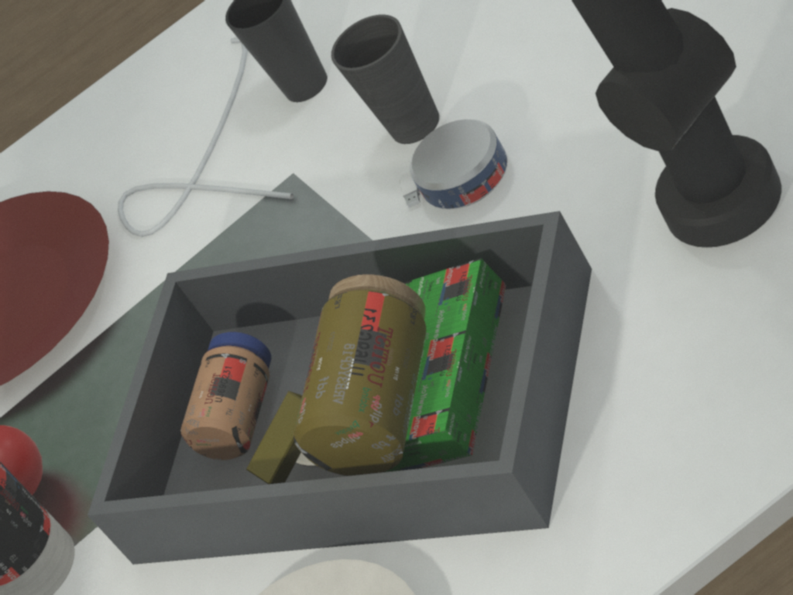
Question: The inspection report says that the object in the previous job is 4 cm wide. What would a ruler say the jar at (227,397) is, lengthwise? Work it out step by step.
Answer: Depth ≈ 178.3 cm
Edges: (209, 457), (245, 334)
Size in the image = sqrt((245 - 209)^2 + (457 - 334)^2) = 128 px
Focal length ≈ 2080 px
Actual size = depth * size in the image / focal length = 178.3 * 128 / 2080 = 11.0 cm
